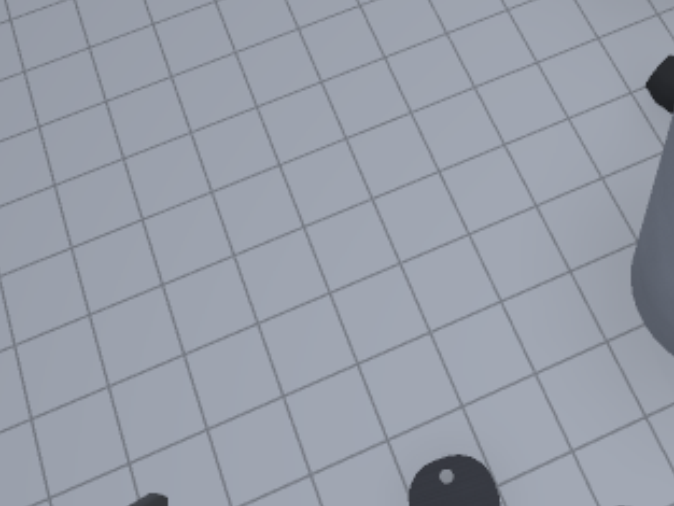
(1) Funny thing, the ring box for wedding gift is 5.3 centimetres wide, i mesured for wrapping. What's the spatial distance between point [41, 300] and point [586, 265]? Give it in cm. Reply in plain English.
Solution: Around 17.3 centimetres, point to point.
